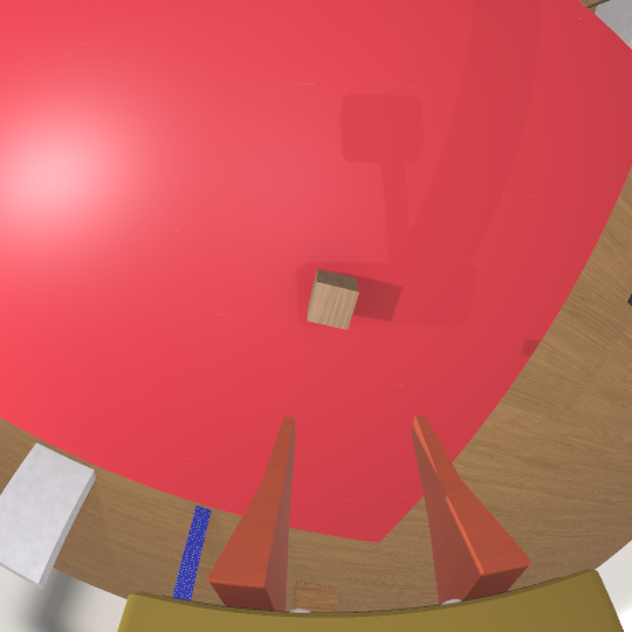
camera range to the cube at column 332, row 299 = 235 mm
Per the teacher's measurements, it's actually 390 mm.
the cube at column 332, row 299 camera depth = 390 mm
